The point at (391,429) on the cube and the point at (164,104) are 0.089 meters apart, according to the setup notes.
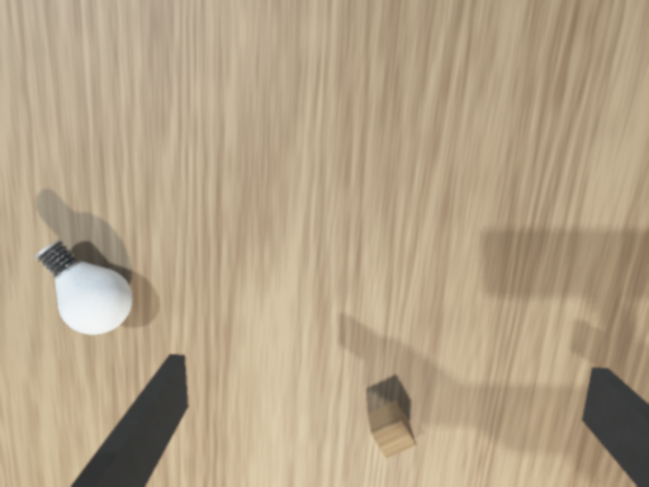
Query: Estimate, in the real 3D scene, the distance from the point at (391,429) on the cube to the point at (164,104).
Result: 0.089 meters.
